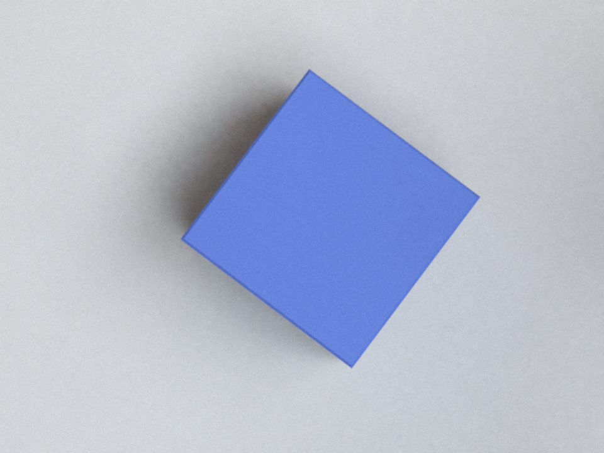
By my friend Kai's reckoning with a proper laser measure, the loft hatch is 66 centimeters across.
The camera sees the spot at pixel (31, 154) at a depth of 49.9 centimeters.
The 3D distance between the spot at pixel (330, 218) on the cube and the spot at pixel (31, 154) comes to 10.8 centimeters.
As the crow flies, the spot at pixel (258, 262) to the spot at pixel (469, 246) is 8.4 centimeters.
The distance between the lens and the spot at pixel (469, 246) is 49.7 centimeters.
